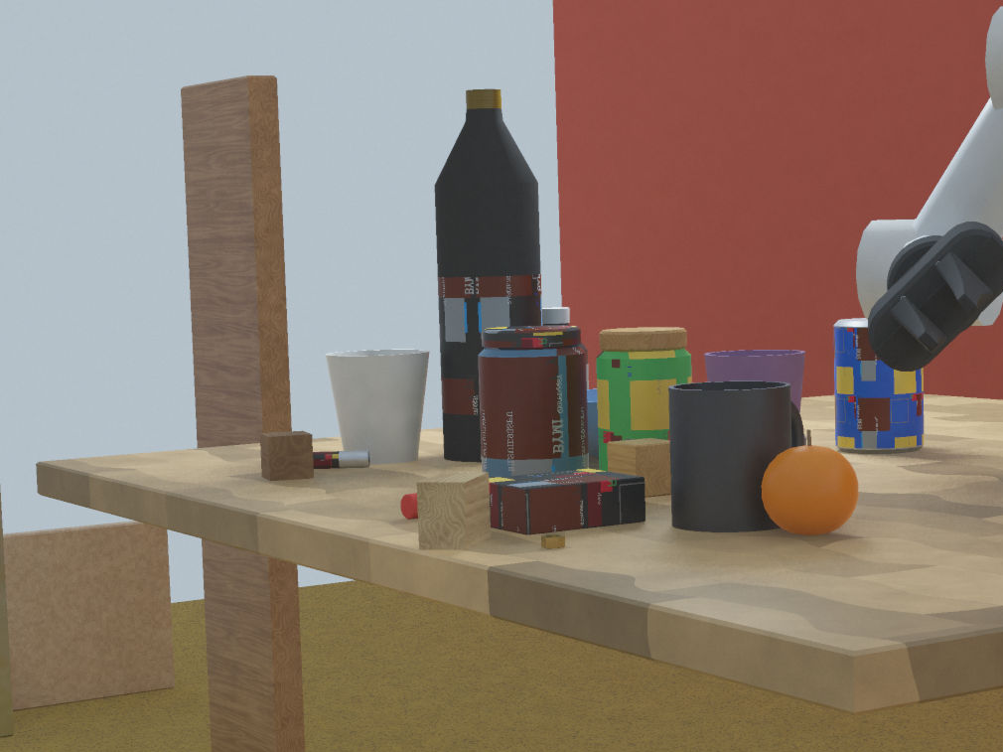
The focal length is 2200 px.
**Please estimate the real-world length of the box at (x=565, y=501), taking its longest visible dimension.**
Looks like 0.1 m.

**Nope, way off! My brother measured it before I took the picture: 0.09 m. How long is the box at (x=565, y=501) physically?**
0.09 m.

